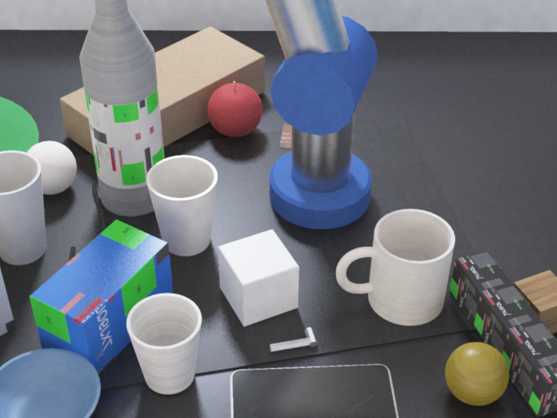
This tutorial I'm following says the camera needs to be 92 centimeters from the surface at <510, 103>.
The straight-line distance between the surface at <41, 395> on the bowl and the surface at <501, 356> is 42 centimeters.
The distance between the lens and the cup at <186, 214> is 96 centimeters.
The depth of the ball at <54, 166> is 105 centimeters.
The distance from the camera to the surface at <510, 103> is 124 centimeters.
